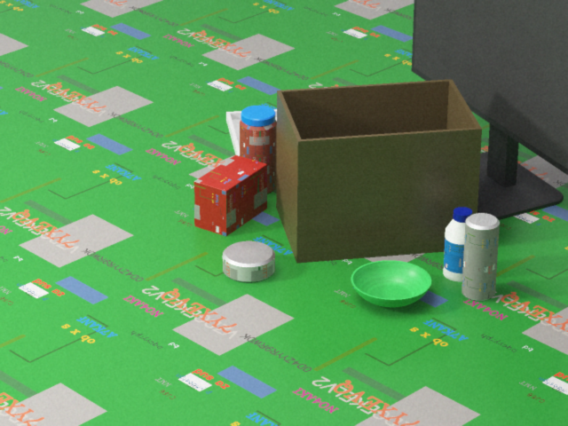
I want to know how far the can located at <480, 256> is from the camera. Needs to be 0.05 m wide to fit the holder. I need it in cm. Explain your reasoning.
True size: about 5.3 cm
Edges: (463, 256), (497, 258)
Apparent size = sqrt((497 - 463)^2 + (258 - 256)^2) = 34 px
Focal length: about 2060 px
Depth = focal length * true size / apparent size = 2060 * 5.3 / 34 = 321.1 cm
